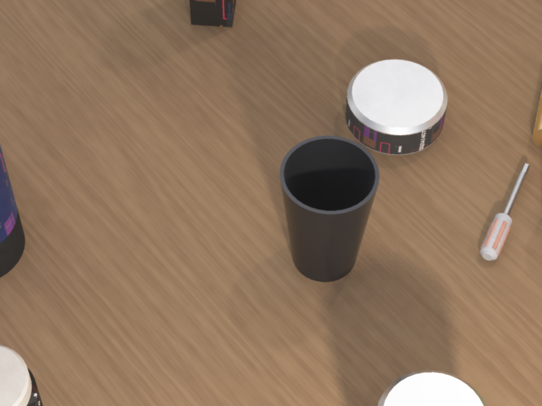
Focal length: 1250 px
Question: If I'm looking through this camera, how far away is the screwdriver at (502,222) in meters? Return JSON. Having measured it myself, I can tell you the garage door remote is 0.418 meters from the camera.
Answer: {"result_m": 1.002}

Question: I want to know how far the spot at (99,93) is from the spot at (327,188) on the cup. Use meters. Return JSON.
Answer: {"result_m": 0.249}

